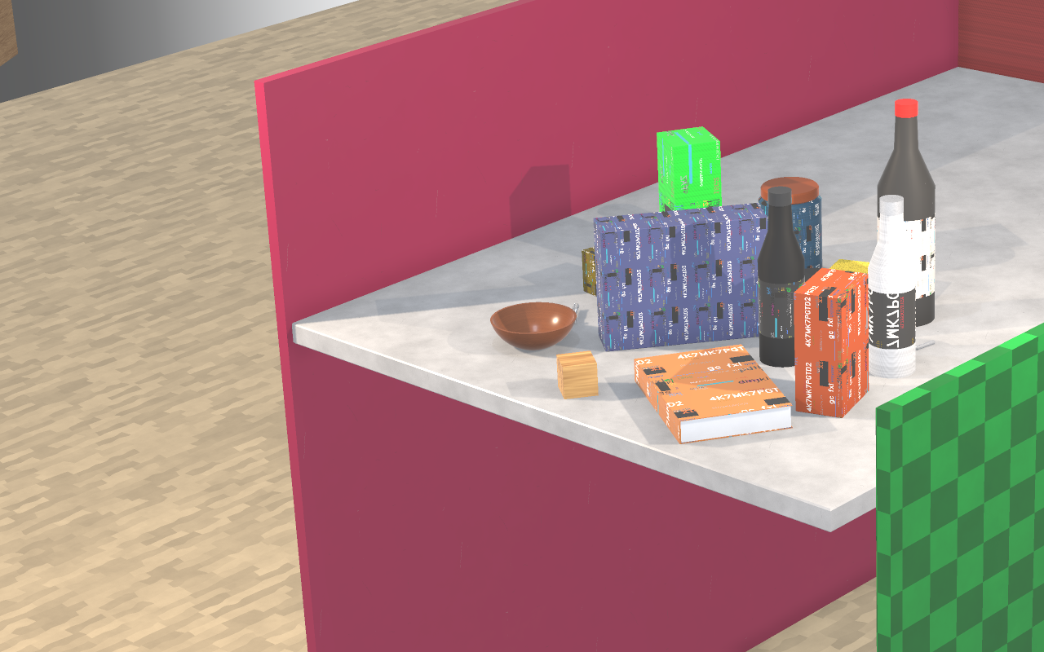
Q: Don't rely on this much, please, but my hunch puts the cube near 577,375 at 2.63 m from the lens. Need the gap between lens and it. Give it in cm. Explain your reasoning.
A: Real span ≈ 5.1 cm
Edges: (558, 377), (597, 372)
Apparent span = √((597 - 558)² + (377 - 372)²) = 39 px
Focal length ≈ 2620 px
Depth = focal length × real span / apparent span = 2620 × 5.1 / 39 = 342.6 cm
